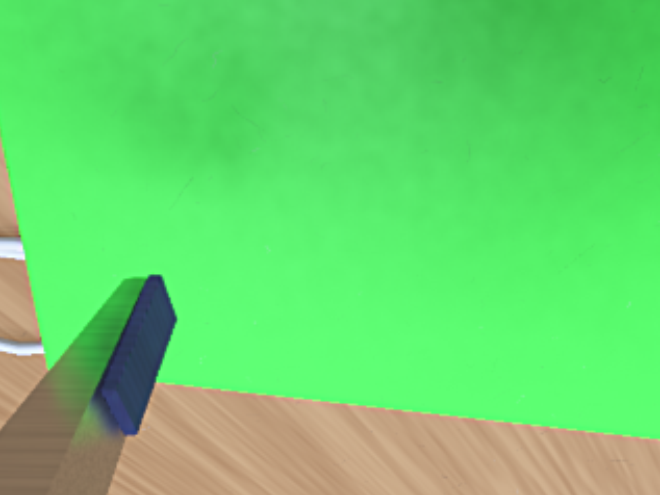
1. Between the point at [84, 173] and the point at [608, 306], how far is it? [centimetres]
9.6 cm
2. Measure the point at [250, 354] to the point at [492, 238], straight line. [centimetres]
5.7 cm
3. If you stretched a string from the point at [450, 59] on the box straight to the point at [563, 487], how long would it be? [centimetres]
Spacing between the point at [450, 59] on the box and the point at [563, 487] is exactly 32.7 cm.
32.7 cm
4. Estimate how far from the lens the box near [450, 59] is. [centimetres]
9.3 cm
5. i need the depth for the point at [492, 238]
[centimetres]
11.5 cm
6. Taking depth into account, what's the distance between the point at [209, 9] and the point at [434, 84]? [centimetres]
3.2 cm
